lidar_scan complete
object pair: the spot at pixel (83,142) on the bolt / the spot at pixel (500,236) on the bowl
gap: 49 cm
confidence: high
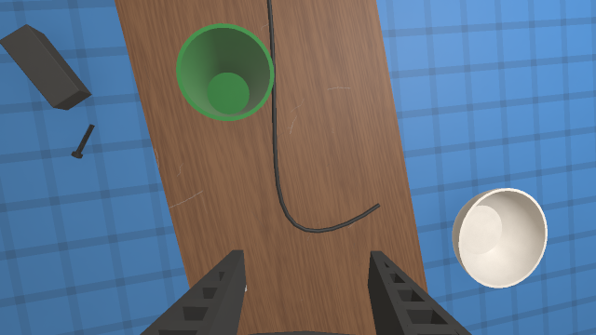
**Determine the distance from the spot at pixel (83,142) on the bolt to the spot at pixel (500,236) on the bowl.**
49 cm

